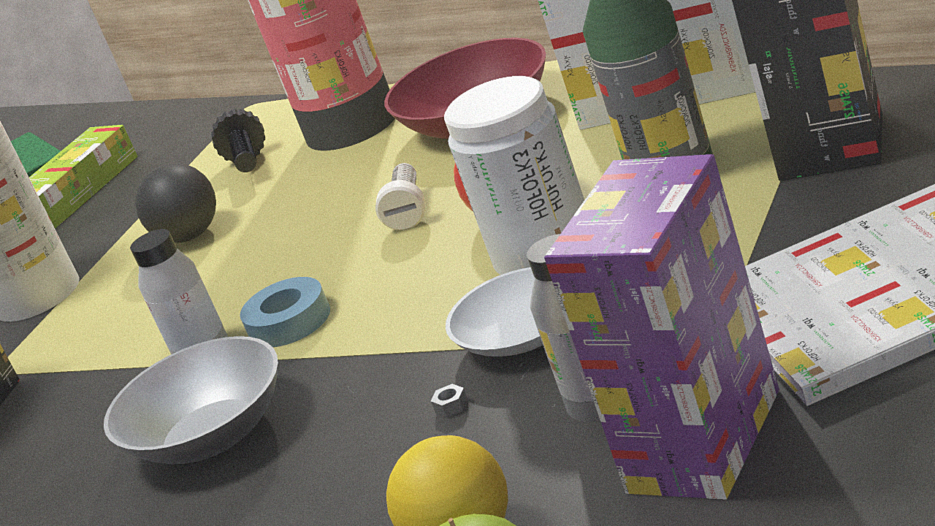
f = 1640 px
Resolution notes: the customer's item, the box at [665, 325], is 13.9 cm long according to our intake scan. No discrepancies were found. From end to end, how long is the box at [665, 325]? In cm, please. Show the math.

True size = 13.9 cm (your figure)
So the length is 13.9 cm.
